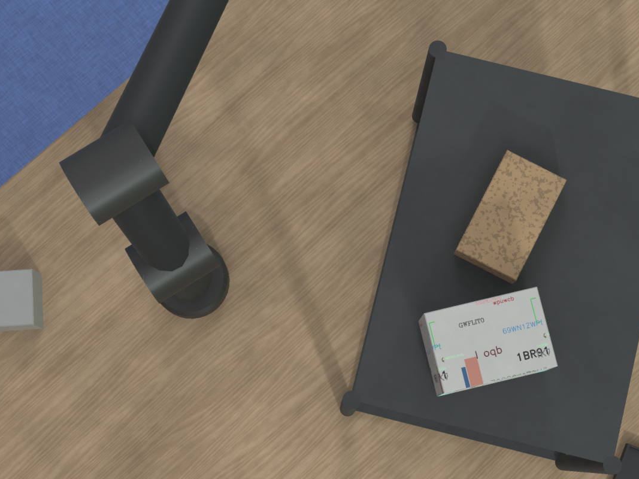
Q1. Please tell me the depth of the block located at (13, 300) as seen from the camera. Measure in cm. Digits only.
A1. 141.6

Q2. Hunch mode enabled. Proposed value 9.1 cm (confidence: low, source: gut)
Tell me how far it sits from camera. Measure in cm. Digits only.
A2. 141.6

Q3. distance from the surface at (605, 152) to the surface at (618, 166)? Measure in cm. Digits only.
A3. 1.7

